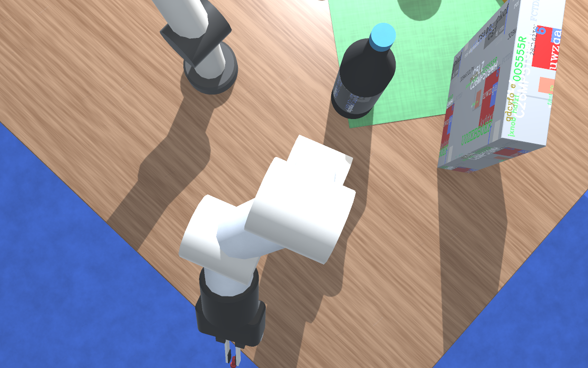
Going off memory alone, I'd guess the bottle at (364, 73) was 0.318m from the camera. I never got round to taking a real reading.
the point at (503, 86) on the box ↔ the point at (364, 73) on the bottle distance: 0.178m.
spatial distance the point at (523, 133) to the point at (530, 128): 0.011m.
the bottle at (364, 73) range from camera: 0.753m.
